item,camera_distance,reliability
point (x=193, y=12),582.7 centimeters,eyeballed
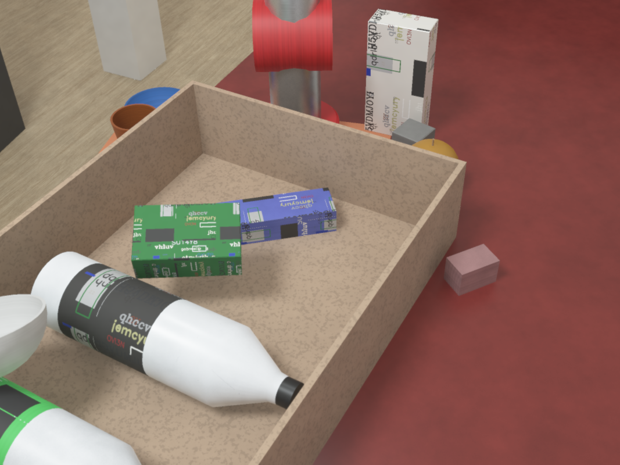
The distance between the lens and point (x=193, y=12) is 310.5 centimeters.
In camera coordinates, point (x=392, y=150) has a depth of 96.2 centimeters.
